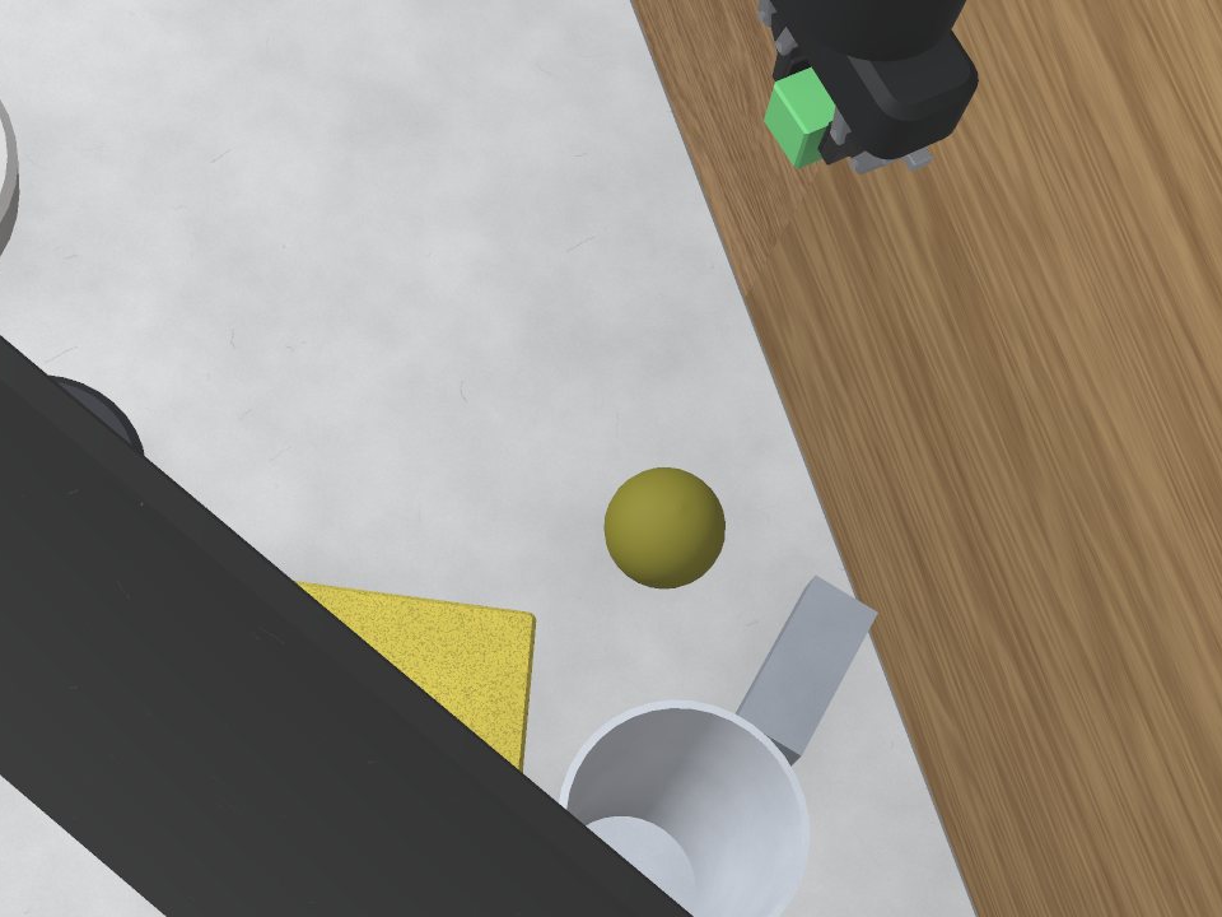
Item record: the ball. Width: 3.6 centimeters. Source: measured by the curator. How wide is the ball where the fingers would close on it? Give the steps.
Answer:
True size = 3.6 cm (given)
Answer: 3.6 cm
